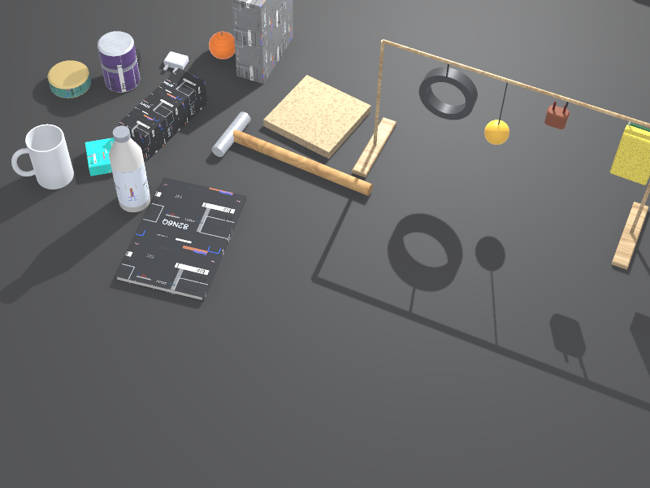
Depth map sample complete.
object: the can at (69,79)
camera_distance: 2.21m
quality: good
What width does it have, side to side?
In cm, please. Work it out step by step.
Distance from the camera = 221.0 cm (your figure)
Edge pixels: (49, 83), (88, 75)
Apparent size = √((88 − 49)² + (83 − 75)²) = 40 px
Focal length ≈ 1060 px
Actual size = distance from the camera × apparent size ÷ focal length = 221.0 × 40 ÷ 1060 = 8.3 cm
